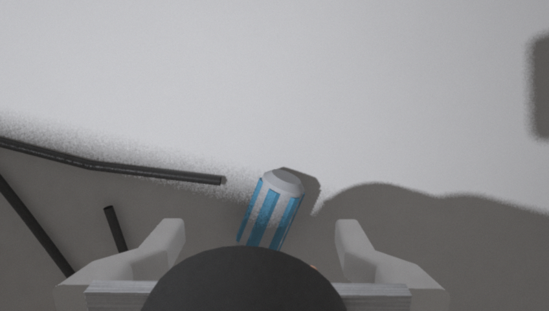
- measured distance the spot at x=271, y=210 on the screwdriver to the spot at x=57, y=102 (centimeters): 11
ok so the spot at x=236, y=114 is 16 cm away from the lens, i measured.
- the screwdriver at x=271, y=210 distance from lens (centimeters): 15.1
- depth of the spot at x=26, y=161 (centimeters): 16.8
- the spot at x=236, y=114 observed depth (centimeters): 16
